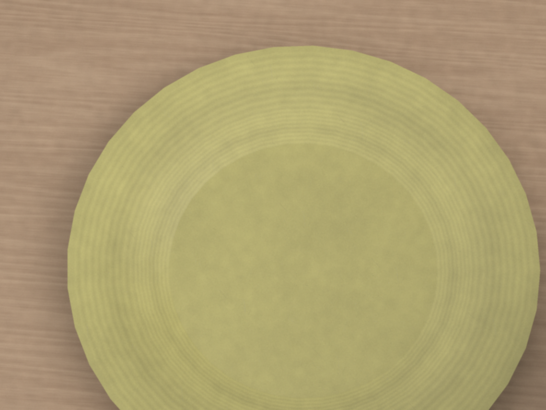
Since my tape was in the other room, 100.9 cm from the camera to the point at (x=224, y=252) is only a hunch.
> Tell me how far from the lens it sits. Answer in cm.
93.2 cm.
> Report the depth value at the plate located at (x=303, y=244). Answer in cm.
93.3 cm.
